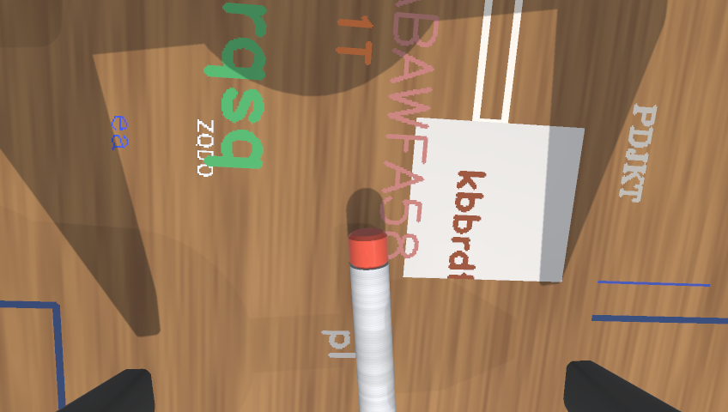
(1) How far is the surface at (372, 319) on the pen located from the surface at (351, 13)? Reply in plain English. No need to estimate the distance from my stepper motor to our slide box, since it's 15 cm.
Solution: From the surface at (372, 319) on the pen to the surface at (351, 13) it is 8 cm.
